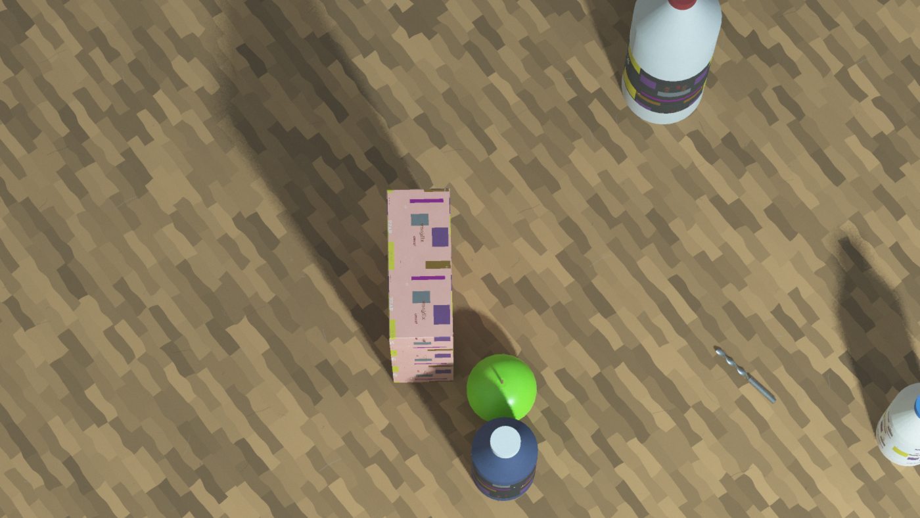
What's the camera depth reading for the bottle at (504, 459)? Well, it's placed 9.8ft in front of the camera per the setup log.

9.8ft

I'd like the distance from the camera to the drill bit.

Roughly 10.3ft

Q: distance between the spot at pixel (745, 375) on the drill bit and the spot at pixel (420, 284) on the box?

Roughly 1.3ft

